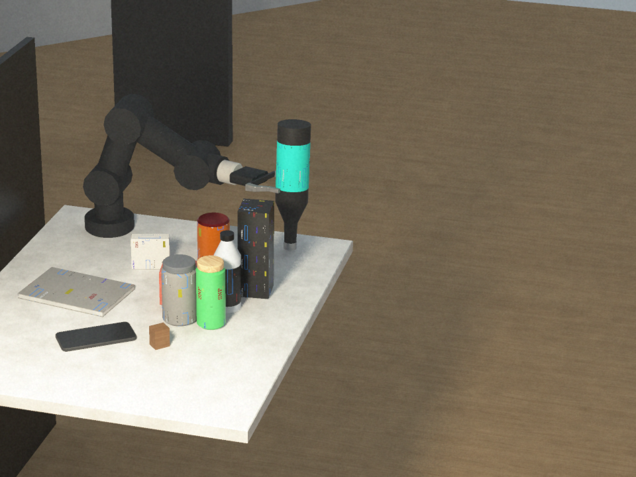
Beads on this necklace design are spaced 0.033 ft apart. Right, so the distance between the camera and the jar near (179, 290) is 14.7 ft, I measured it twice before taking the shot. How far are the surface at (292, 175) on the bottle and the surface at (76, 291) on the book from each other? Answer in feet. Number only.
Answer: 2.3
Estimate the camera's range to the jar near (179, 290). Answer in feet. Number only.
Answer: 14.7
